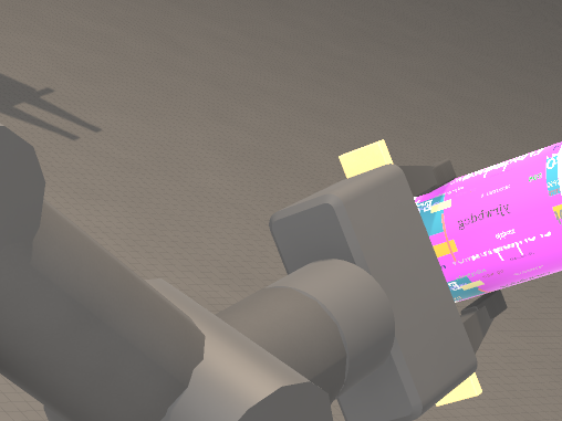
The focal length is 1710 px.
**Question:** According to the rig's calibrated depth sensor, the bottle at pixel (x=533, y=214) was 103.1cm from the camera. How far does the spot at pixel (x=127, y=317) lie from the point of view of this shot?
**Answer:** ~74.3cm

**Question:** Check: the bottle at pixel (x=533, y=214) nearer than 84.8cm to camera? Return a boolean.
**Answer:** False

